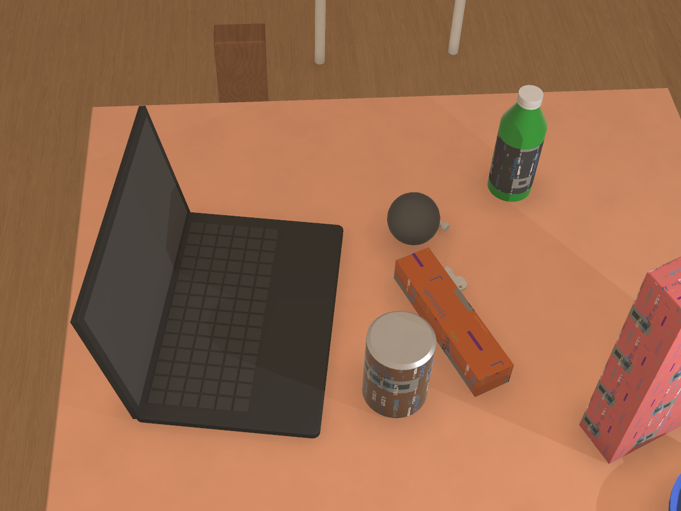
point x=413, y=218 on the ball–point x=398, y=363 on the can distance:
24.8 cm
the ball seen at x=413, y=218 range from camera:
119.8 cm
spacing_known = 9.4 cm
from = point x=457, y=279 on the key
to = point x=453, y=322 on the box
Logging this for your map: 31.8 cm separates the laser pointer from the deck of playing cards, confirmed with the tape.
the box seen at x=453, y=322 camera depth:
112.5 cm
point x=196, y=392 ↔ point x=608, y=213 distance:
58.5 cm
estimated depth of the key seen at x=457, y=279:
120.5 cm
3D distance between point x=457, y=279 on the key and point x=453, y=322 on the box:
9.4 cm
